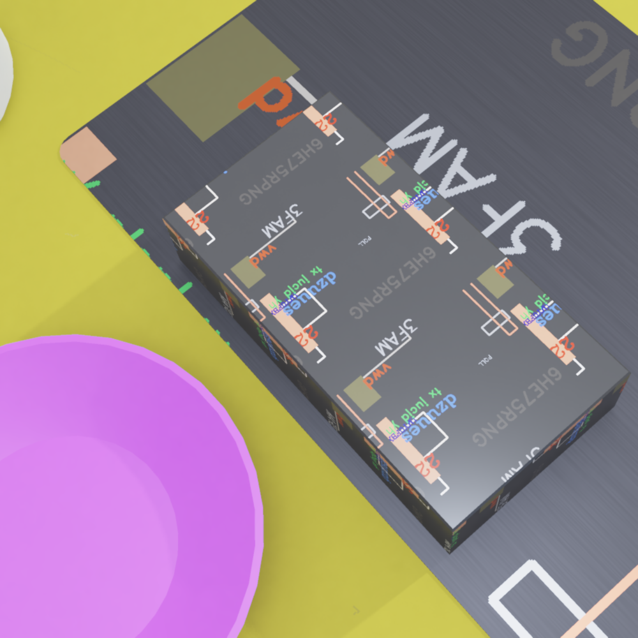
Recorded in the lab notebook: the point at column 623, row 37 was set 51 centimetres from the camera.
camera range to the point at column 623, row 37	51 centimetres
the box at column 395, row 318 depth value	42 centimetres
